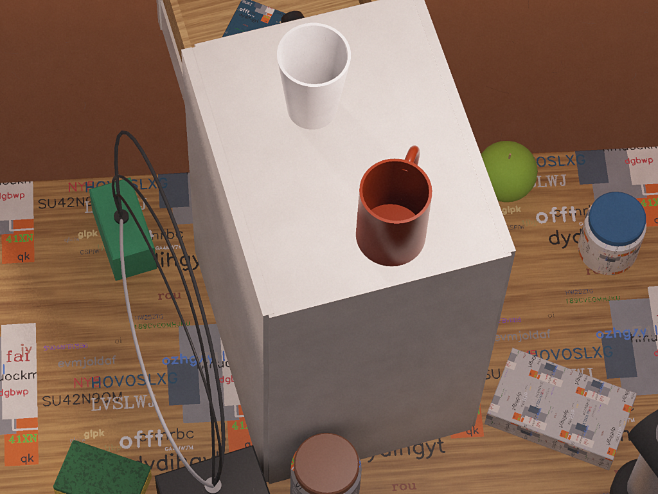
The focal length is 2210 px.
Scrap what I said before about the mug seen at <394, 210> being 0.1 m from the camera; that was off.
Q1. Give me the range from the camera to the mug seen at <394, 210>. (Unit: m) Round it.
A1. I'd say 2.3 m.

